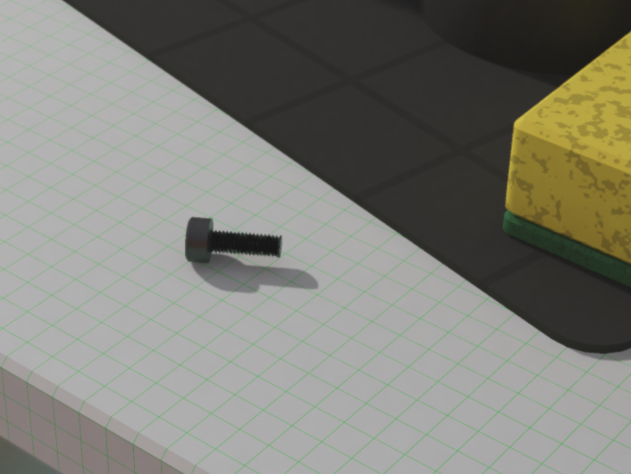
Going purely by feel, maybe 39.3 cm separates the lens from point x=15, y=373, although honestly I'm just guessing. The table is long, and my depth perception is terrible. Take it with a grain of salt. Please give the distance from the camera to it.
Looks like 40.4 cm.
